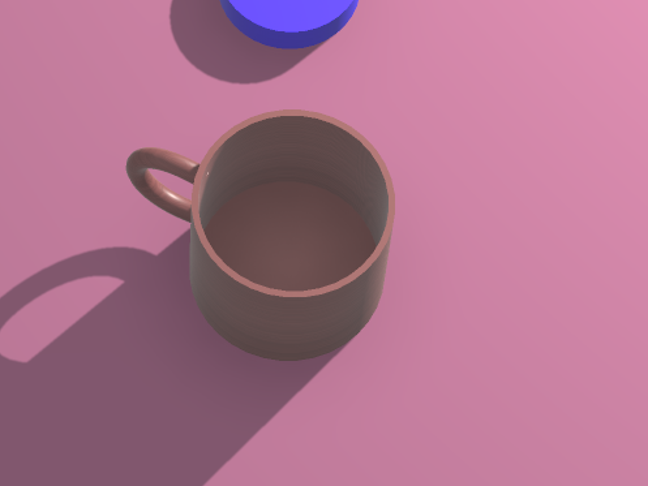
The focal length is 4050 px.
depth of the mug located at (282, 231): 189 centimetres
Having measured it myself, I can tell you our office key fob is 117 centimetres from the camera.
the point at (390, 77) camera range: 193 centimetres
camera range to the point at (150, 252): 189 centimetres
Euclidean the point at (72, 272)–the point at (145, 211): 5 centimetres
